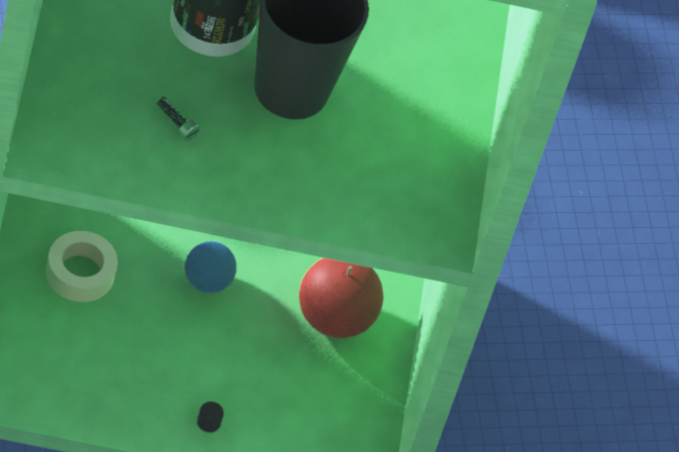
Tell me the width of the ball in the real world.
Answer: 0.04 meters or so.
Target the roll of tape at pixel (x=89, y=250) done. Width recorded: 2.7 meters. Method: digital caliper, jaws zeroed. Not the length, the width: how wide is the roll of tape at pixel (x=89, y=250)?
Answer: I think there's been a mix-up: it looks like 0.05 meters, not 2.7 meters.
